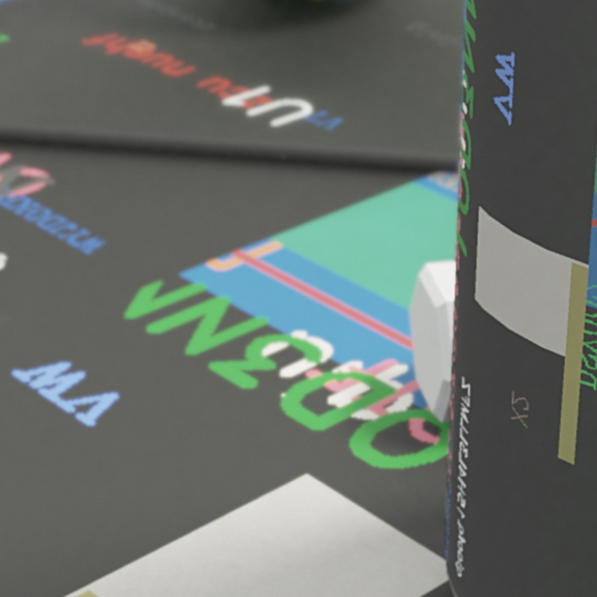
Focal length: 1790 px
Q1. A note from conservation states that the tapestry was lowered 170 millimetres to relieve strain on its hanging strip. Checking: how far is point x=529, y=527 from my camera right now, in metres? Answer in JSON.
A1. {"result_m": 0.185}

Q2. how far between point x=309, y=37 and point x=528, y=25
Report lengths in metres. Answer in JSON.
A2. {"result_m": 0.219}

